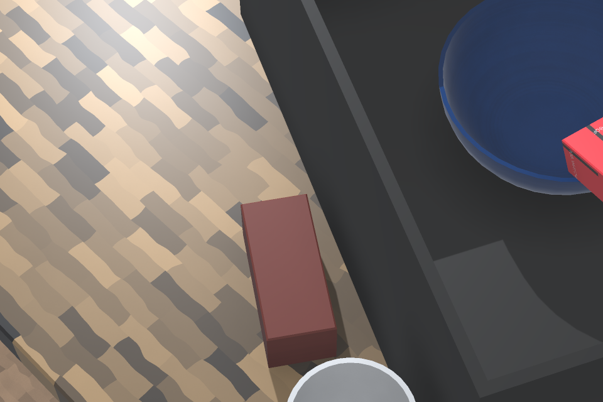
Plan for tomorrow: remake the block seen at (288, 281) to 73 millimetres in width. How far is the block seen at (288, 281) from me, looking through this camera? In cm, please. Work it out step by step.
Physical size ~ 4.4 cm
Edge pixels: (253, 287), (324, 273)
Size in the image = sqrt((324 - 253)**2 + (287 - 273)**2) = 72 px
Focal length ~ 1410 px
Depth = focal length * physical size / size in the image = 1410 * 4.4 / 72 = 86.2 cm
